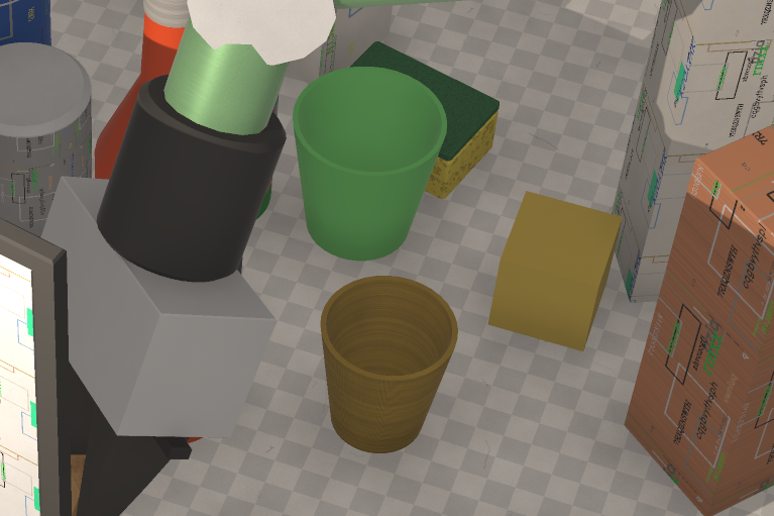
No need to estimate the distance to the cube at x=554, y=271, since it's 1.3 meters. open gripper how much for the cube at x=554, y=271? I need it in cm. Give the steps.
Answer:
Depth ≈ 130.0 cm (from the question)
Edges: (501, 255), (605, 285)
Size in the image = √((605 - 501)² + (285 - 255)²) = 108 px
Focal length ≈ 2410 px
Real size = depth × size in the image / focal length = 130.0 × 108 / 2410 = 5.8 cm
